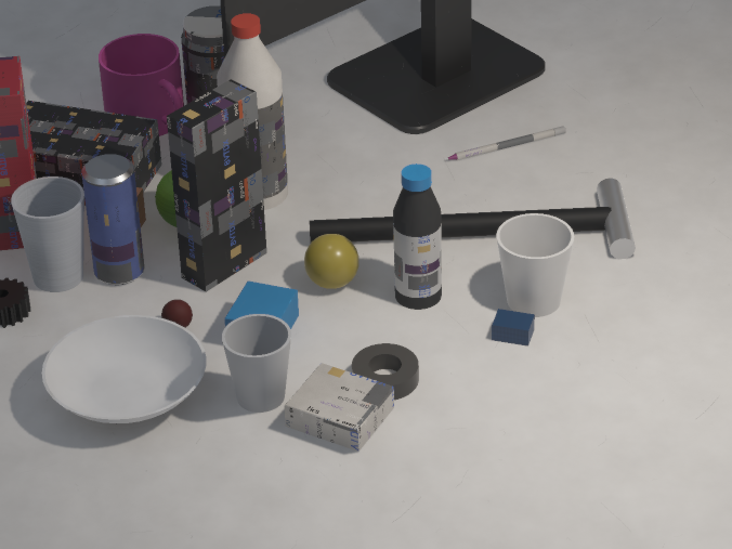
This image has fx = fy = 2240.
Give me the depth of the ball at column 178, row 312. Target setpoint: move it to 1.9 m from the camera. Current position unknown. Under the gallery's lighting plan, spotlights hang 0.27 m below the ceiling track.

2.25 m

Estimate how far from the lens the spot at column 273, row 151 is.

2.39 m

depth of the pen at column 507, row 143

2.51 m

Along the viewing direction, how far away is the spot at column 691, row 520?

2.03 m

